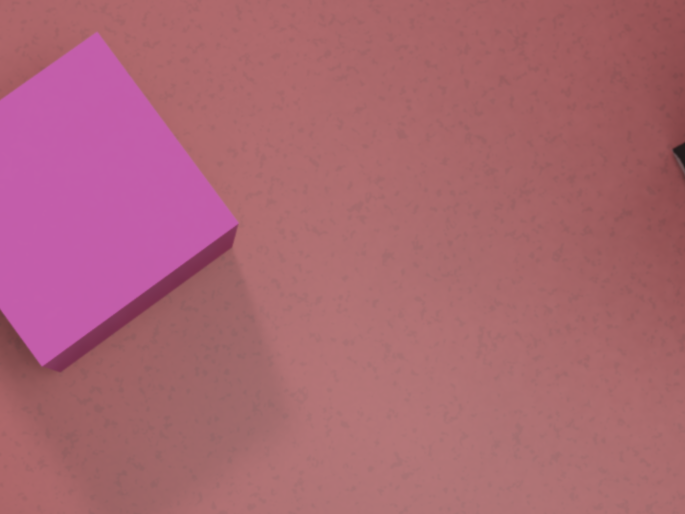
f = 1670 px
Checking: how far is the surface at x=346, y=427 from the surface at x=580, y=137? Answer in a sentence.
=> I get 6 centimeters.
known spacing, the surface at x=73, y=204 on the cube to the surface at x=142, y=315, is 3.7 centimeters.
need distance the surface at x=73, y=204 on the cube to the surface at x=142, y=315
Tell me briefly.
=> 3.7 centimeters, as you mentioned.
